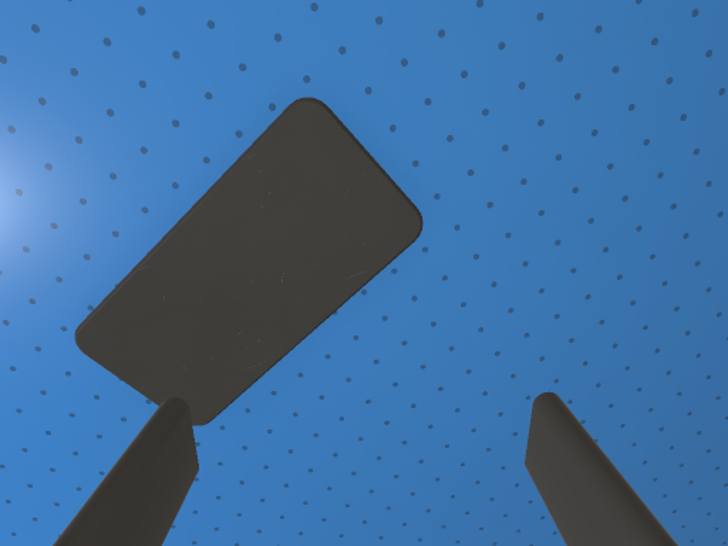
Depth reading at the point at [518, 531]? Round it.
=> ~0.25 metres
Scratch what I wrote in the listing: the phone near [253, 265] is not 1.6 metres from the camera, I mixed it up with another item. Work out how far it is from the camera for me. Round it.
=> ~0.17 metres
